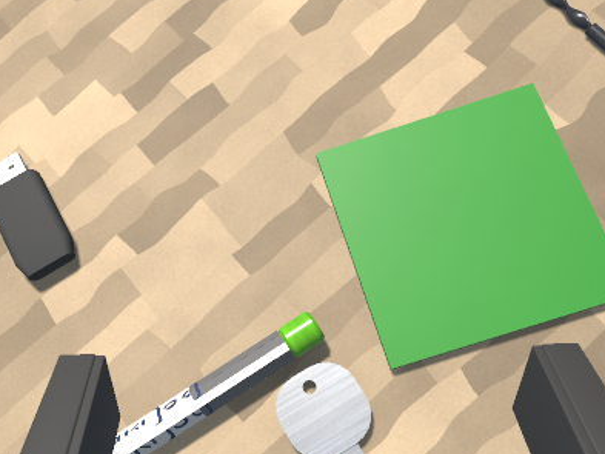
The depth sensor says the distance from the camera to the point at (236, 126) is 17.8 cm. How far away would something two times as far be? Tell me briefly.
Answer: It works out to 35.6 cm.
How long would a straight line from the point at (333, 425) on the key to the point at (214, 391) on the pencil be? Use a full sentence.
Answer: The Euclidean distance from the point at (333, 425) on the key to the point at (214, 391) on the pencil measures 2.9 cm.
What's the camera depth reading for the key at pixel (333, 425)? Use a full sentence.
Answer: Relative to the camera, the key at pixel (333, 425) sits at a depth of 14.8 cm.
